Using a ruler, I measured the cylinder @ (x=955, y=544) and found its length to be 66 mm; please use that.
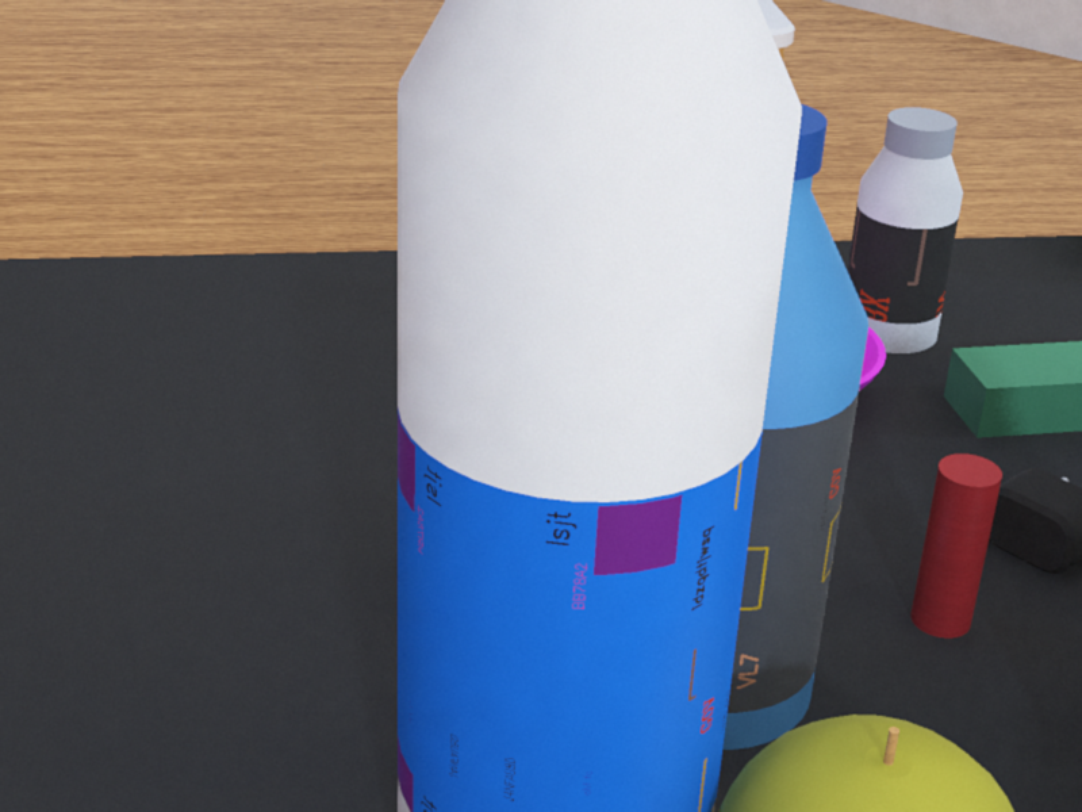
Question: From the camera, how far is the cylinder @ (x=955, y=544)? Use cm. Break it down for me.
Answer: Actual size ≈ 6.6 cm, as given
Opposite edges: (937, 636), (973, 454)
Size in pixels = √((973 − 937)² + (636 − 454)²) = 186 px
Focal length ≈ 1680 px
Distance from the camera = focal length × actual size ÷ size in pixels = 1680 × 6.6 ÷ 186 = 59.6 cm
